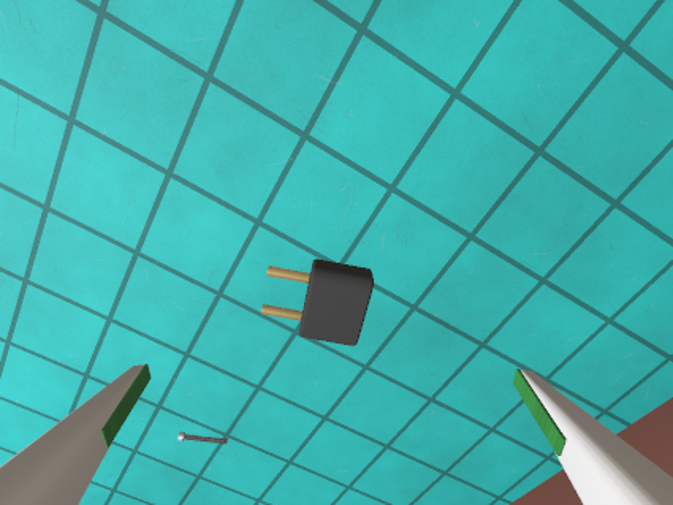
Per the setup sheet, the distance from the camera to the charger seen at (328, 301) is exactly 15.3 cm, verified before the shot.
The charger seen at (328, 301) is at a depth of 15.3 cm.
